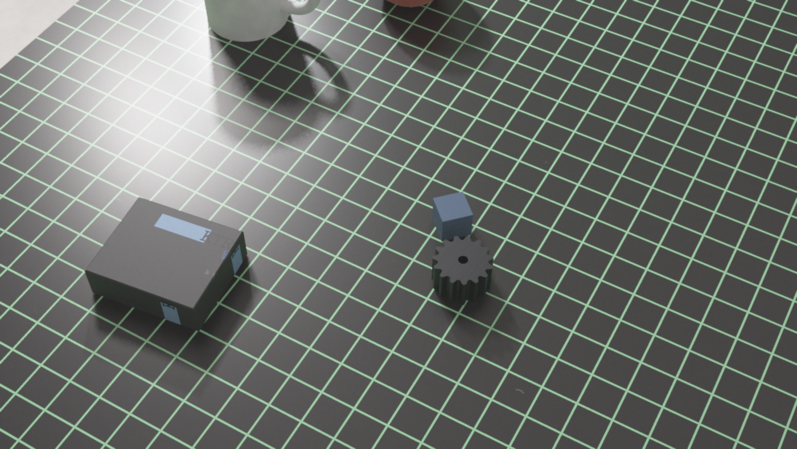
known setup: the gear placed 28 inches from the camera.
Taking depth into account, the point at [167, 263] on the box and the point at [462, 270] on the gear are 7.6 inches apart.
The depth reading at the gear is 28 inches.
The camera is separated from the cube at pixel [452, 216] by 29.2 inches.
